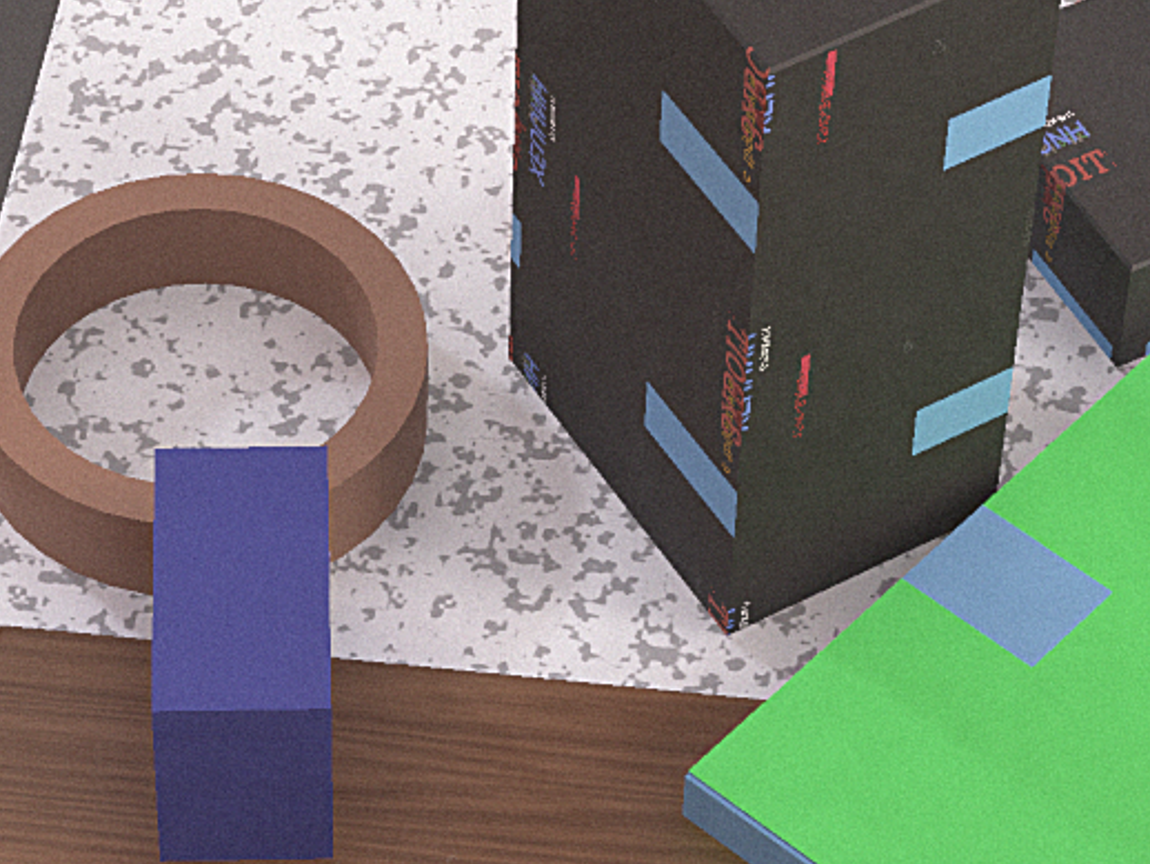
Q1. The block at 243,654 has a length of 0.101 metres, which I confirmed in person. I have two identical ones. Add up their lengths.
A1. 0.202 metres.

